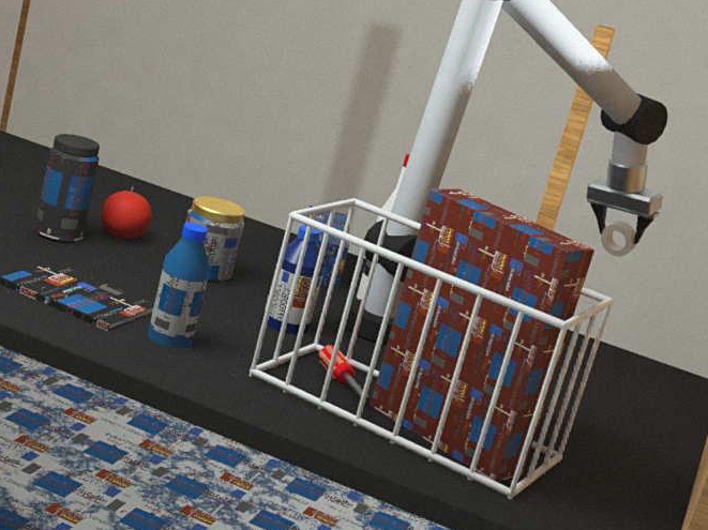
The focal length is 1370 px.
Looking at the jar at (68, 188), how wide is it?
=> Somewhere near 0.07 metres.
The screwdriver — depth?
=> 1.73 metres, roughly.
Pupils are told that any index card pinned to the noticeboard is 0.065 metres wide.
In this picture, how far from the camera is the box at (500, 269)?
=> 1.55 metres.
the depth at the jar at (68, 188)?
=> Maybe 1.97 metres.
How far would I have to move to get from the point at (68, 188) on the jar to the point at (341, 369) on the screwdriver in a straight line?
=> 0.51 metres
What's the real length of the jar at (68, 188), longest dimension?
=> Roughly 0.15 metres at its longest.
